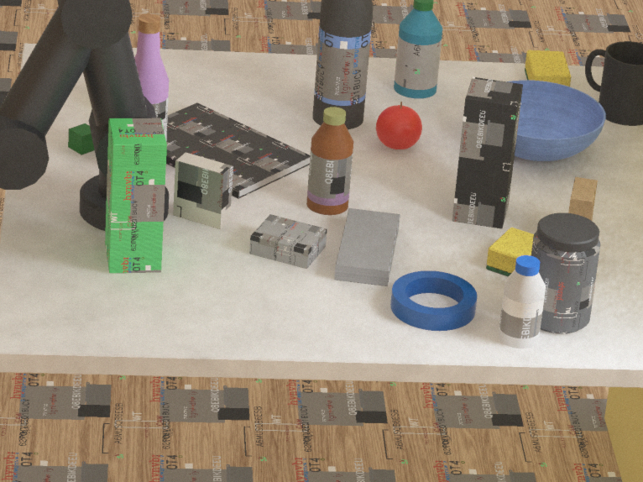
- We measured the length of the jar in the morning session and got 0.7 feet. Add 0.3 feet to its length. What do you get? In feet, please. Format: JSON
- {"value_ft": 1}
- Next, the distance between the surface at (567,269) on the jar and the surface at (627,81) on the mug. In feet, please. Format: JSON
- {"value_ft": 2.9}
